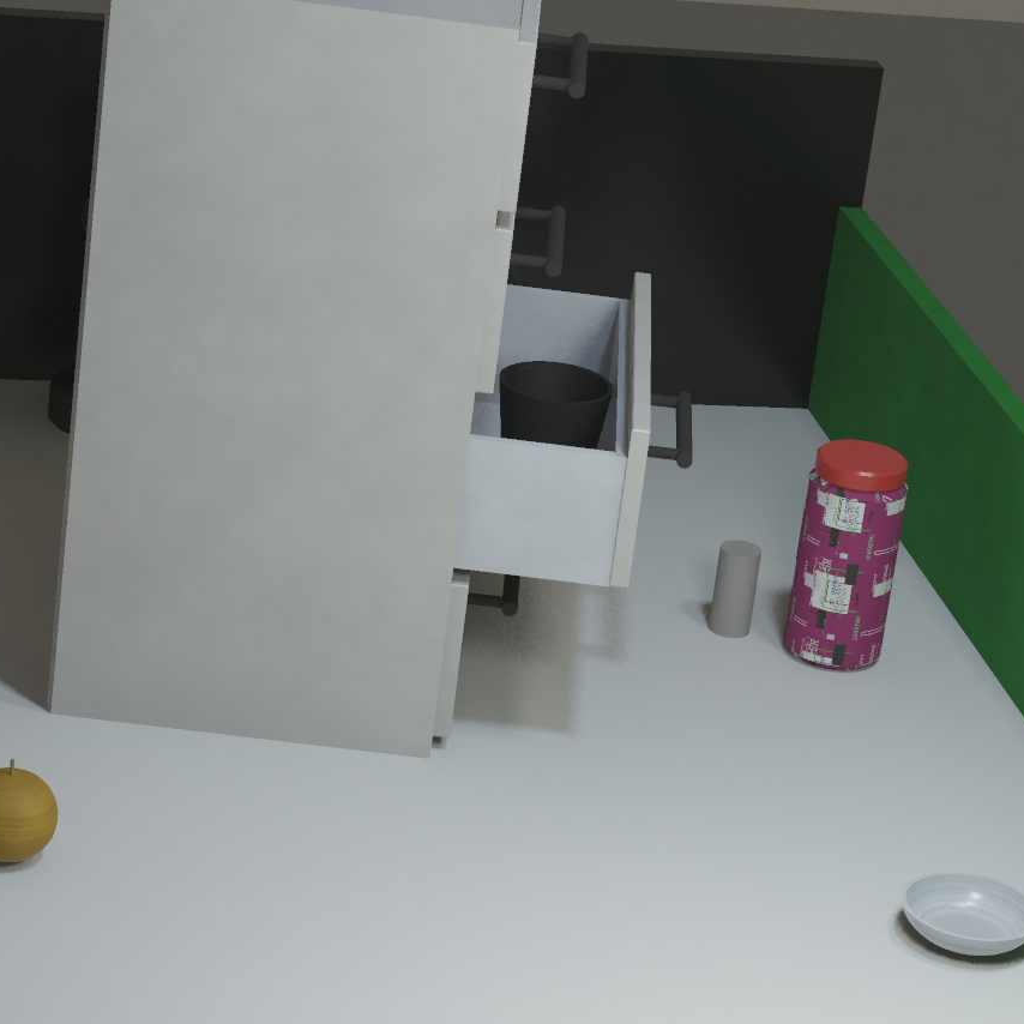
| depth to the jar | 2.93 m. |
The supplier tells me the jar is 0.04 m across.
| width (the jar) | 0.04 m. |
